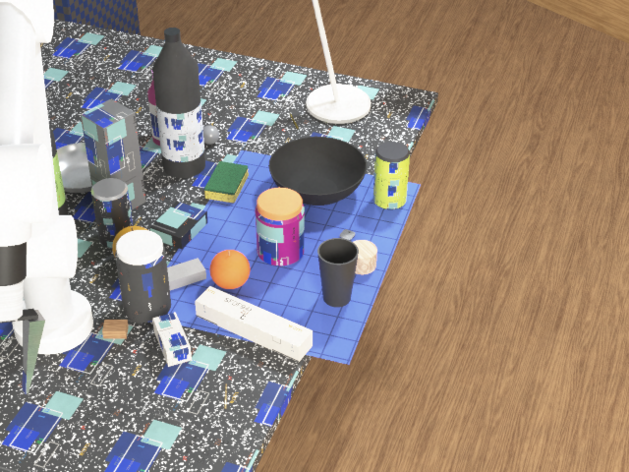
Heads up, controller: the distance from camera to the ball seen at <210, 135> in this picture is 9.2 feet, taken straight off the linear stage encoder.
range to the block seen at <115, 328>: 7.5 feet
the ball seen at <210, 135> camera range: 9.2 feet
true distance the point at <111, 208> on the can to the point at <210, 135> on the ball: 1.5 feet
